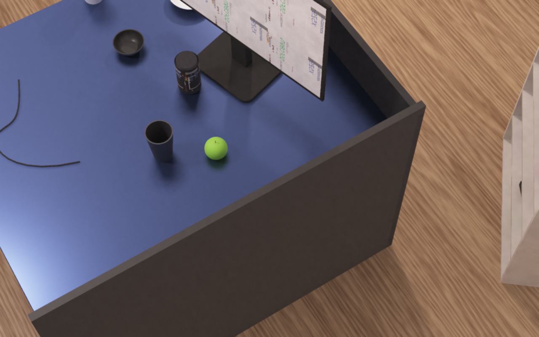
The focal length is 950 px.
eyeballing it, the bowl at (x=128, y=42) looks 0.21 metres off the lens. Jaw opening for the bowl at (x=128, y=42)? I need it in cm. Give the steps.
Depth ≈ 273.0 cm
Opposite edges: (112, 42), (143, 42)
Apparent span = 143 − 112 = 31 px
Physical span = depth × apparent span ÷ focal length = 273.0 × 31 ÷ 950 = 8.9 cm
